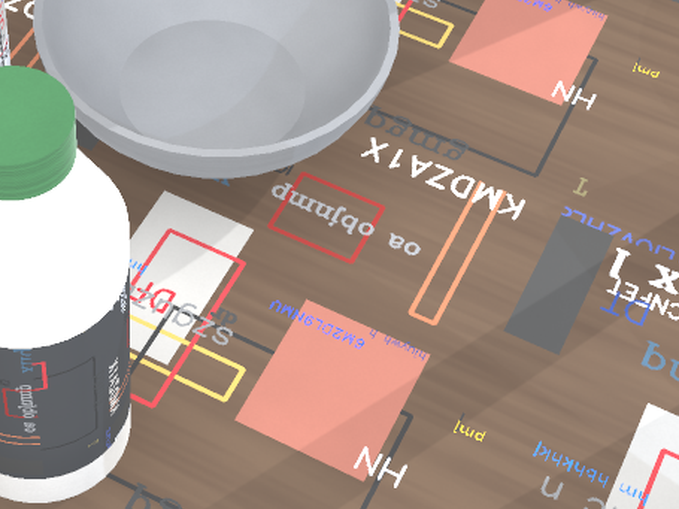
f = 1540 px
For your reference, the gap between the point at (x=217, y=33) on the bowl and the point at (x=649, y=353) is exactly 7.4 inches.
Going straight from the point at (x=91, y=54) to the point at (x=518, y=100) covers 6 inches.
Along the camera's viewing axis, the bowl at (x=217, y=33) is 21.8 inches out.
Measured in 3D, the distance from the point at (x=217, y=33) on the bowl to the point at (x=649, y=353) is 7.4 inches.
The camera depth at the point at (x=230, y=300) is 19.3 inches.
